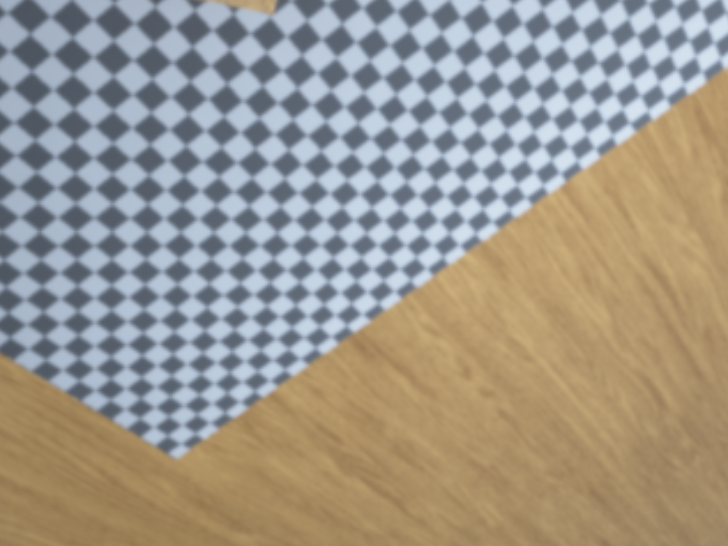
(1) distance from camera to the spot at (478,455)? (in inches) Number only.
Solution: 78.6
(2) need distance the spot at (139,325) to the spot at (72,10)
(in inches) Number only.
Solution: 5.6
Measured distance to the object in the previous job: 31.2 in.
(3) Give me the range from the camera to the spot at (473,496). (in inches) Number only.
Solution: 82.4
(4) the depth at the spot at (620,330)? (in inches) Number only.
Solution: 73.3
